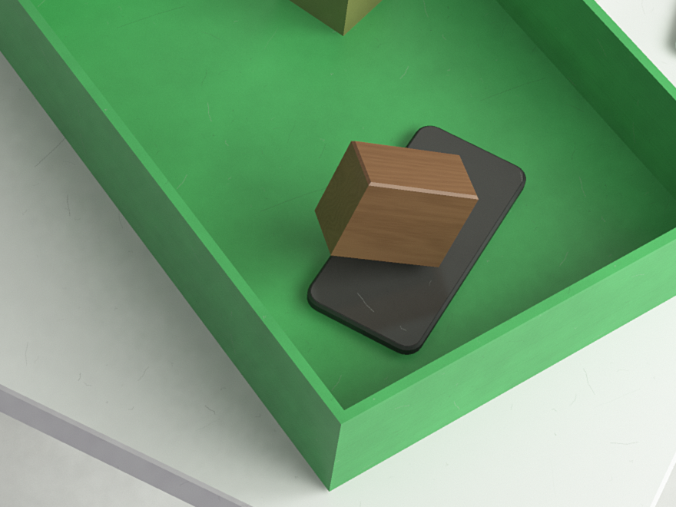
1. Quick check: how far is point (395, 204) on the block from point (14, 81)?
Approximately 0.9 ft.
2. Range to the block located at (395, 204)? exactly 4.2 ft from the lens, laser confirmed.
4.2 ft.
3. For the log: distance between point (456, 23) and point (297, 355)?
Approximately 1.1 ft.
